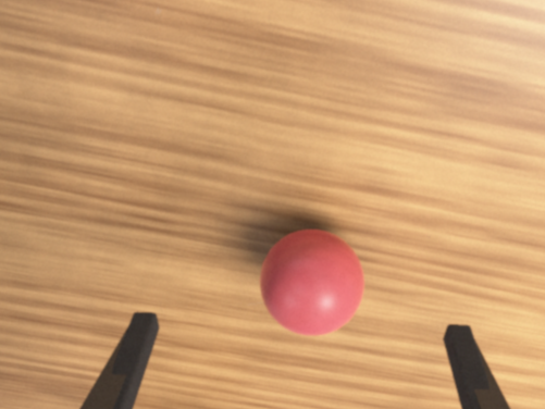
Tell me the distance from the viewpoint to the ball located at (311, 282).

Roughly 15.9 centimetres.

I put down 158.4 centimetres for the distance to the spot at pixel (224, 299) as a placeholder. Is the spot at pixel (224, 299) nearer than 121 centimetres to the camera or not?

Yep.

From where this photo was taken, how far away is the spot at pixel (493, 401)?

Roughly 11.3 centimetres.

